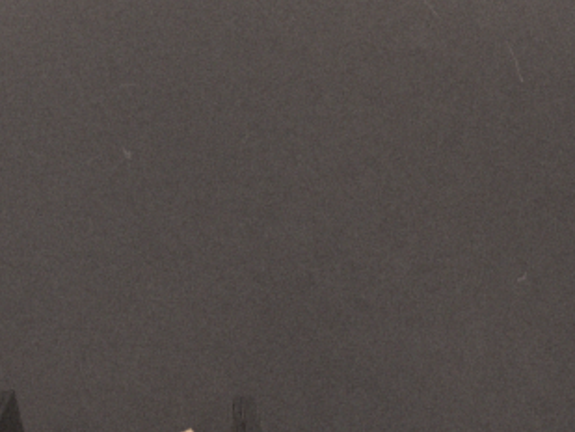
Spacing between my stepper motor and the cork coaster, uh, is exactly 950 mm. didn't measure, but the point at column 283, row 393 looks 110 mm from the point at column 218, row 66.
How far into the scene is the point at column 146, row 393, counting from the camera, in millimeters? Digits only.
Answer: 134
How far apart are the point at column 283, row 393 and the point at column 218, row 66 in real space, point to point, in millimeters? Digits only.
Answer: 143
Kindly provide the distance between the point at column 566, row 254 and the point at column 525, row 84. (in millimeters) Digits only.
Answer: 94
